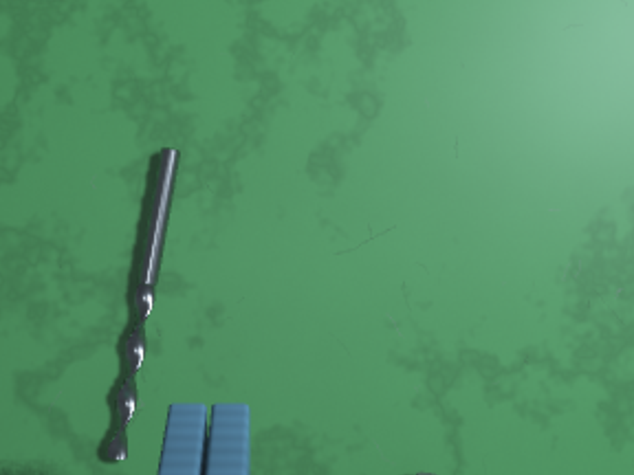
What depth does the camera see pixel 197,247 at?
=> Roughly 0.167 metres
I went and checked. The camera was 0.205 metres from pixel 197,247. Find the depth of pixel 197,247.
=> 0.205 metres
